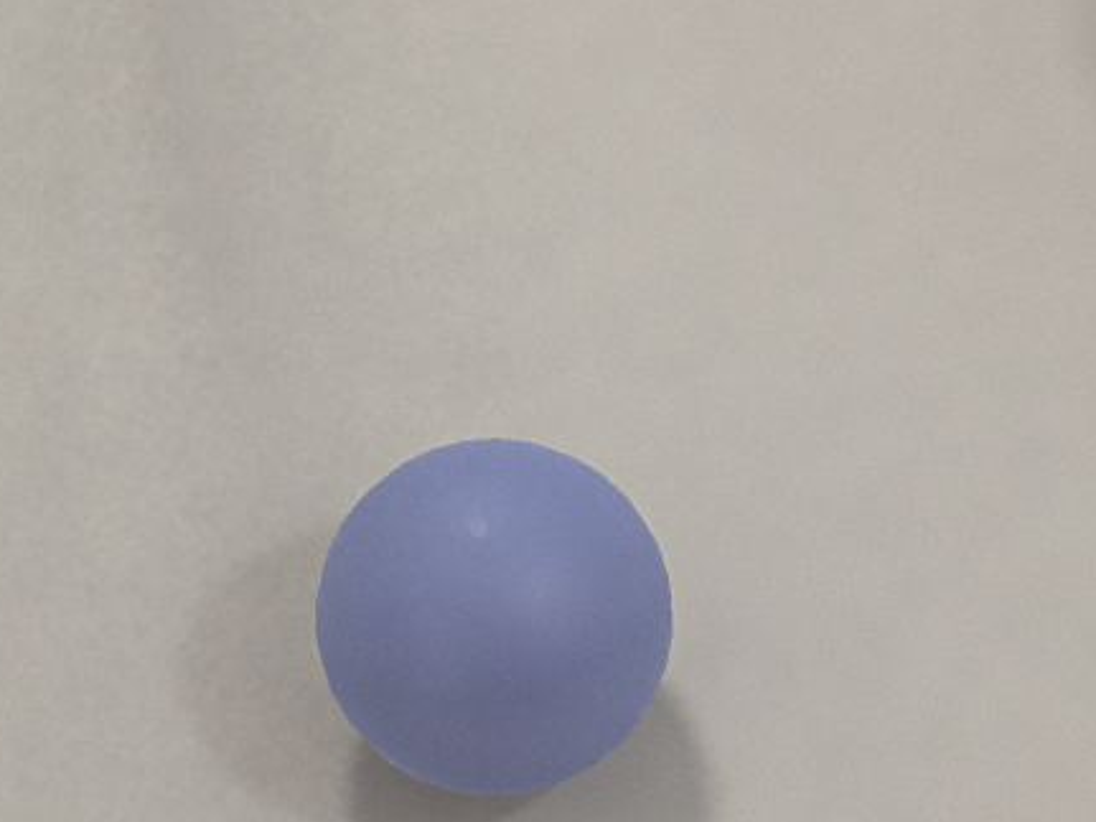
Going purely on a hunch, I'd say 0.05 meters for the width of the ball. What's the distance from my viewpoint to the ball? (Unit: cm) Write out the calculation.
True size ≈ 6.5 cm
Endpoints: (327, 562), (662, 674)
Apparent size = √((662 − 327)² + (674 − 562)²) = 353 px
Focal length ≈ 6760 px
Distance = focal length × true size / apparent size = 6760 × 6.5 / 353 = 124.5 cm
